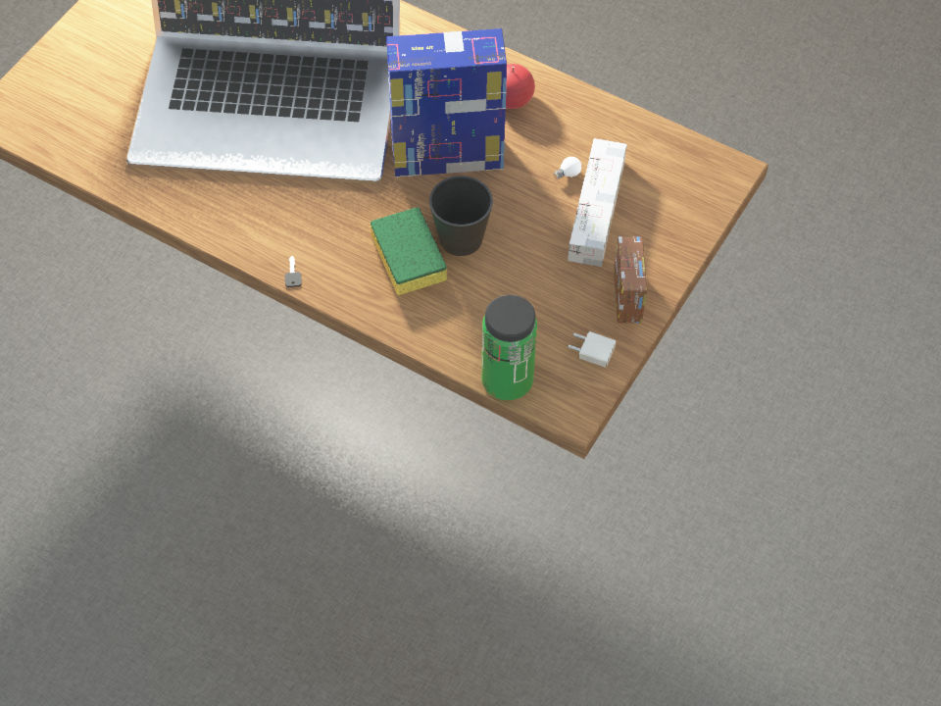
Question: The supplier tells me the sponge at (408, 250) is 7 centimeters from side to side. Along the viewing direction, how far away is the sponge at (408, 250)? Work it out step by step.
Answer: Real span ≈ 7.0 cm (from the question)
Edge pixels: (383, 261), (434, 239)
Span in pixels = √((434 − 383)² + (261 − 239)²) = 56 px
Focal length ≈ 1710 px
Depth = focal length × real span ÷ span in pixels = 1710 × 7.0 ÷ 56 = 213.8 cm
